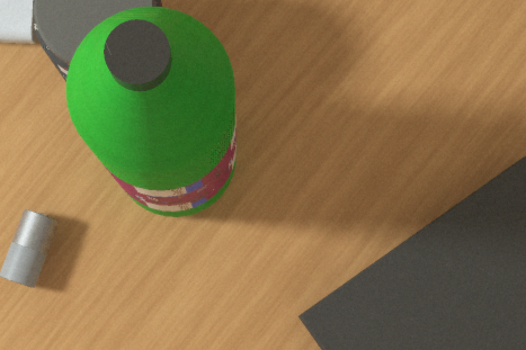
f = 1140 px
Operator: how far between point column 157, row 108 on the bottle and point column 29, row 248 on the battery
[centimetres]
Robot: Approximately 27.7 cm.
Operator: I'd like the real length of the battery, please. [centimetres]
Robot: Approximately 5 cm.
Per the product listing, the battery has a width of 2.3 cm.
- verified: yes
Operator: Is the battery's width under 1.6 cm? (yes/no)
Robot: No.
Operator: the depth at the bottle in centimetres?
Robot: Approximately 50.5 cm.
